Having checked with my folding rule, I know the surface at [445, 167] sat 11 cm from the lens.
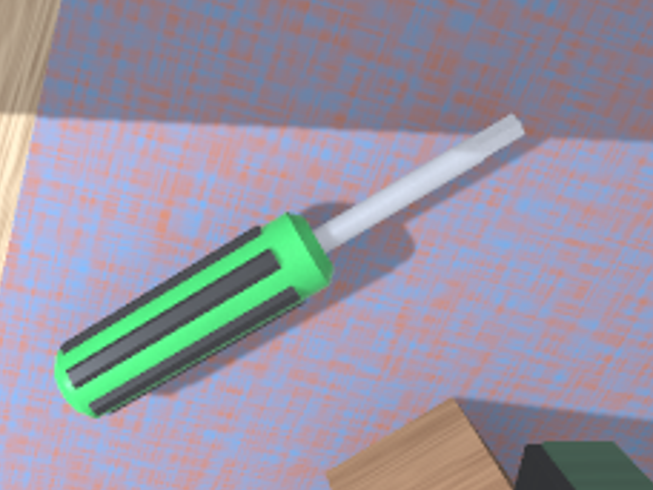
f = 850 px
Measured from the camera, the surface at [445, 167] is 11 cm away.
